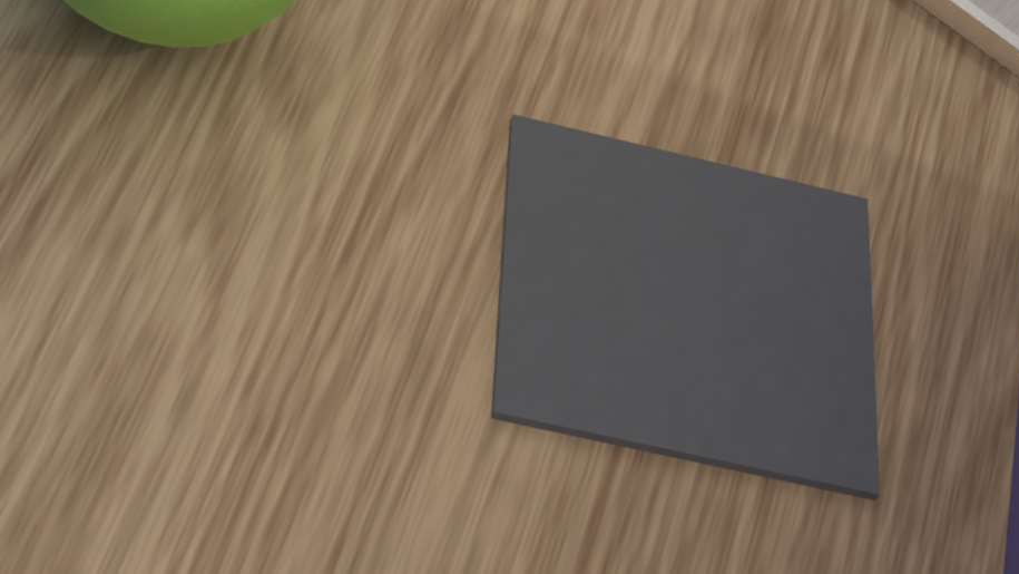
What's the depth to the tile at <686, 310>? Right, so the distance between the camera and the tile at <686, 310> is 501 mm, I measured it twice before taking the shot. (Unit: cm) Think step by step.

Distance from the camera = 50.1 cm (your figure)
Answer: 50.1 cm
